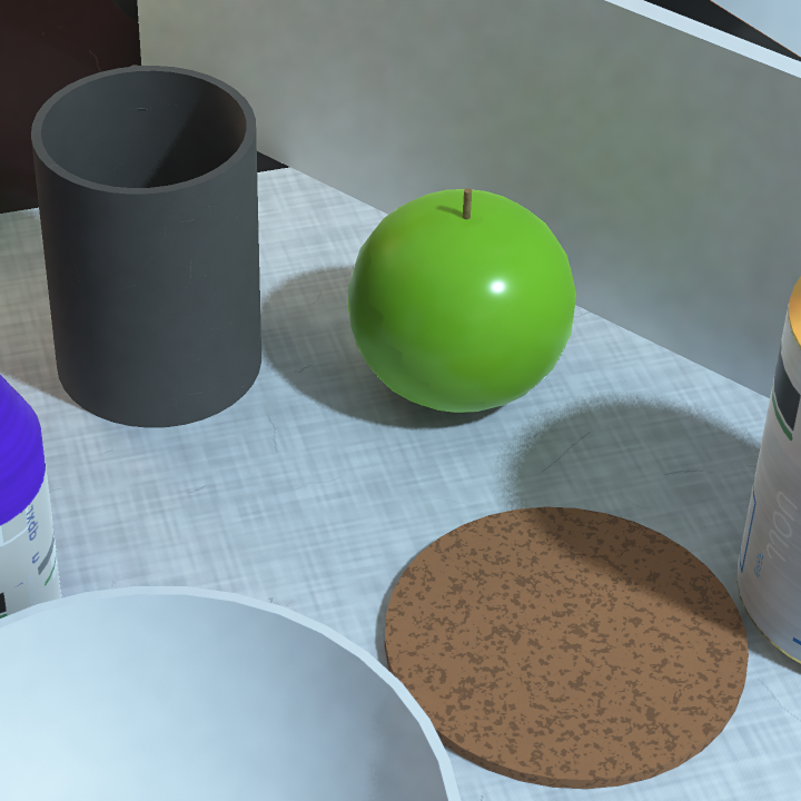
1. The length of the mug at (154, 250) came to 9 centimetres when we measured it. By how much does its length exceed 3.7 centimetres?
That would be 5.3 centimetres.
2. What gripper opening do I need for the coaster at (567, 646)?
8.1 centimetres wide.
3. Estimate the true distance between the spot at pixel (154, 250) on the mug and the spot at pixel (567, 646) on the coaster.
I get 13.2 centimetres.
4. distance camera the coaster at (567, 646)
The camera is 46.7 centimetres from the coaster at (567, 646).
